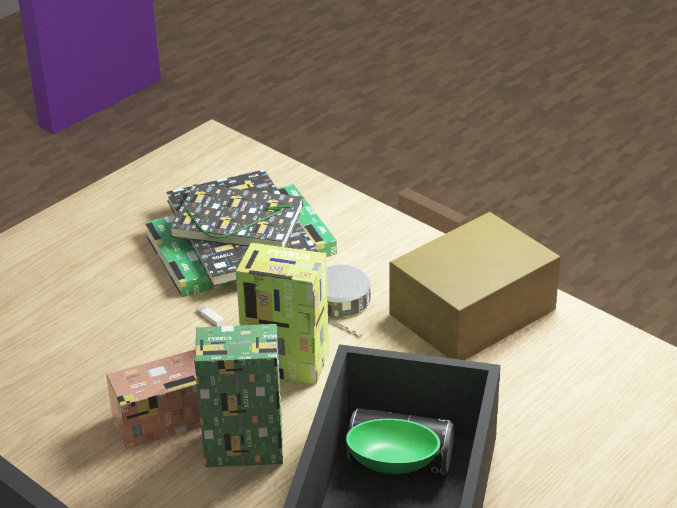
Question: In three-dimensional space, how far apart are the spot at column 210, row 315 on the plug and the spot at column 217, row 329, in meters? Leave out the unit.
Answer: 0.29

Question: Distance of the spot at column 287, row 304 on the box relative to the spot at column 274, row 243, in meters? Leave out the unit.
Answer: 0.25

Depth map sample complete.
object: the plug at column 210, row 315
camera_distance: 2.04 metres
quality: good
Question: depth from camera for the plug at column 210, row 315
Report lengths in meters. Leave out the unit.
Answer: 2.04

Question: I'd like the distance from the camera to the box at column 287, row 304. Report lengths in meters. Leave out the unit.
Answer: 1.86

